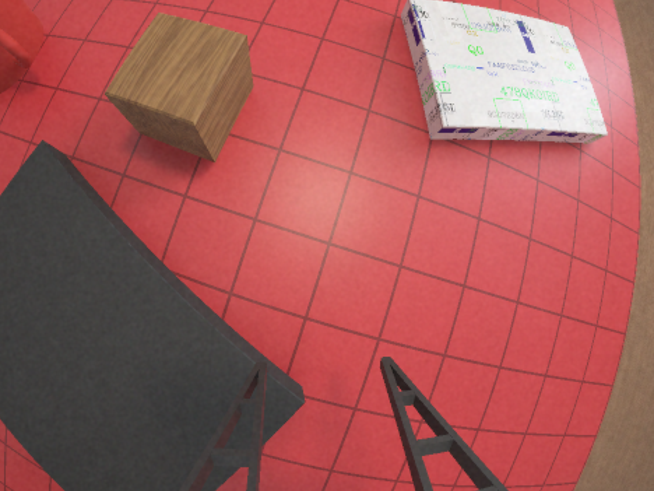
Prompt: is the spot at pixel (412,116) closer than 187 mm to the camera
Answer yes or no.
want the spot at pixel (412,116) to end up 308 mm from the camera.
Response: no

